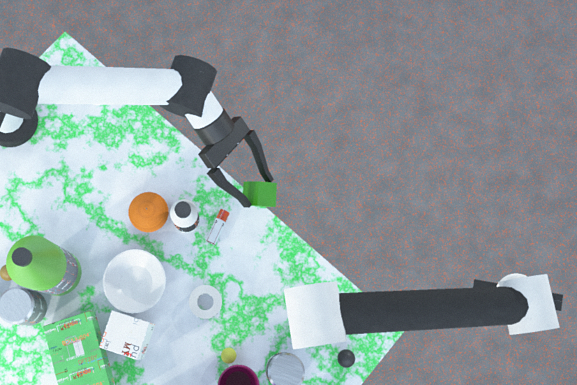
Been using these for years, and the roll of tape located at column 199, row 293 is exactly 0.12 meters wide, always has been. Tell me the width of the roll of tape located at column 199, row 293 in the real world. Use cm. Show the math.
Physical size ~ 12.0 cm (given)
No estimate is needed, so the answer is 12.0 cm.
